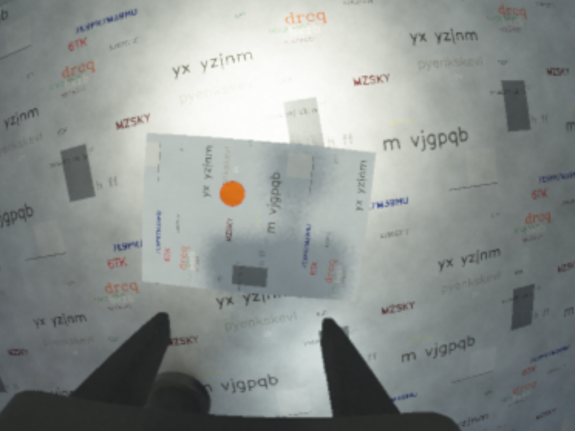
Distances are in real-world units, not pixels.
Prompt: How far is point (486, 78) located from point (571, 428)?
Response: 1882 millimetres

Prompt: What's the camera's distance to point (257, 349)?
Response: 453 millimetres

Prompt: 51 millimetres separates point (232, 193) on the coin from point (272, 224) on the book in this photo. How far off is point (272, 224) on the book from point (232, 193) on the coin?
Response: 51 millimetres

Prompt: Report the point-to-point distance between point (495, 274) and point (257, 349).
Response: 316 millimetres

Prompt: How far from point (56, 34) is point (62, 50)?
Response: 24 millimetres

